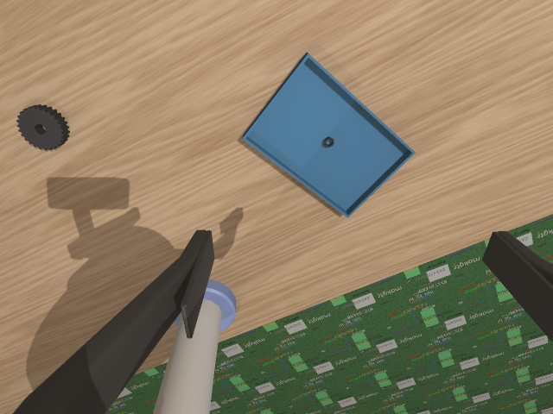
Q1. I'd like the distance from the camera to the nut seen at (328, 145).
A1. Maybe 13.9 inches.

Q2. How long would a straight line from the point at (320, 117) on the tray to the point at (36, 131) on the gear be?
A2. I get 11.4 inches.

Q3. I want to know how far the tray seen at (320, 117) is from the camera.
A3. Estimated at 13.5 inches.

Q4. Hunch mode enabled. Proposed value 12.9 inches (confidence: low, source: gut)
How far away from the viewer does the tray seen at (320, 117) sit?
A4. 13.5 inches.

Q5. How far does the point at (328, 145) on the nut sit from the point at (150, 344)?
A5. ~11.7 inches

